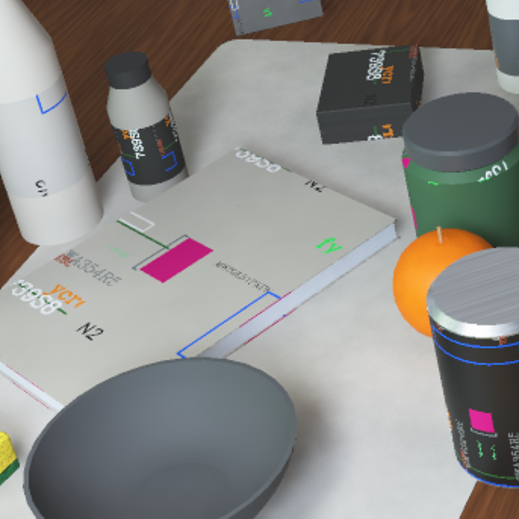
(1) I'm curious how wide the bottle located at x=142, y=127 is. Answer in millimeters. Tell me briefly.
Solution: 43 millimeters wide.
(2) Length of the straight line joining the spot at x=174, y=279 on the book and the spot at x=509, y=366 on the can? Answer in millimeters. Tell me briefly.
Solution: Roughly 314 millimeters.
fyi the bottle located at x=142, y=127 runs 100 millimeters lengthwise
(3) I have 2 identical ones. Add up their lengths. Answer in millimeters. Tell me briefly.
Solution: That comes to 200 millimeters.
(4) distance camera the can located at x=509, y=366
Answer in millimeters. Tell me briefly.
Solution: The depth is 826 millimeters.
